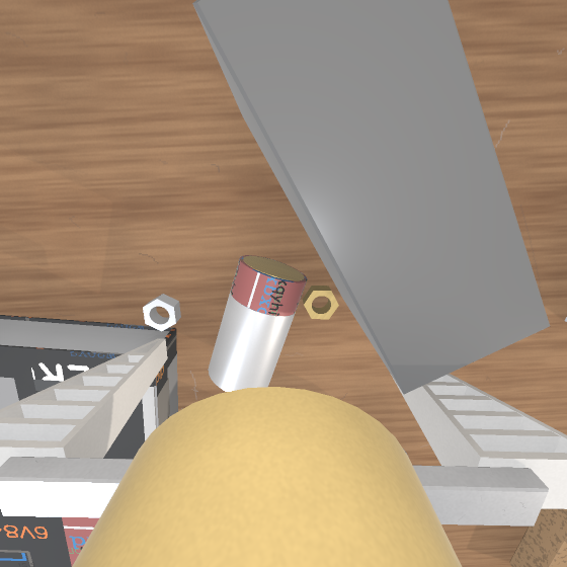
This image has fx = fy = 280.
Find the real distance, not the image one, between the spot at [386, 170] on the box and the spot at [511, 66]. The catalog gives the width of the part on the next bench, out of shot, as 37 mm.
Close to 122 mm.
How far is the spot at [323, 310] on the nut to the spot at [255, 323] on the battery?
Somewhere around 45 mm.
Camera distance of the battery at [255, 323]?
The camera is 121 mm from the battery at [255, 323].
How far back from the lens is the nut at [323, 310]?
Maybe 151 mm.
